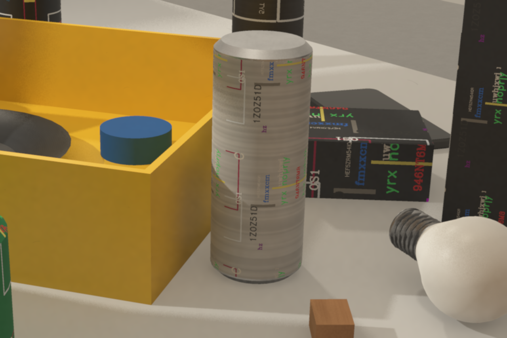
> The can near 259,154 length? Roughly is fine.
Maybe 14 cm.
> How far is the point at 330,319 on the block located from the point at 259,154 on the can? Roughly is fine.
Just about 10 cm.
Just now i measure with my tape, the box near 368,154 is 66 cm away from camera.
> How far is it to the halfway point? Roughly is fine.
Going by the figure you gave, it's 33 cm.
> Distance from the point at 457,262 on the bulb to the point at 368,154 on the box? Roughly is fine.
18 cm
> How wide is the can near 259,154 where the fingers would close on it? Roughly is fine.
5 cm
